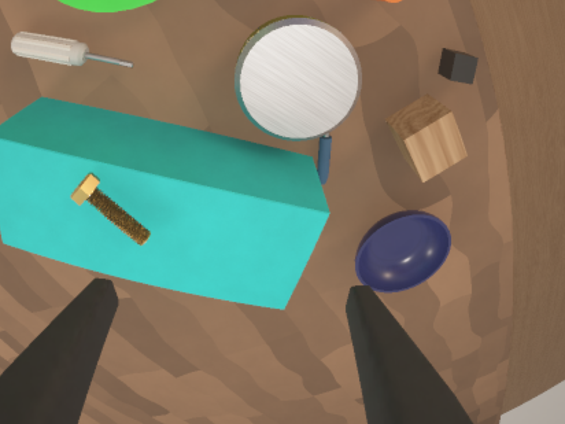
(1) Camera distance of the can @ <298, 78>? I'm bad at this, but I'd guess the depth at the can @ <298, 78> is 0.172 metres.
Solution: 0.219 metres
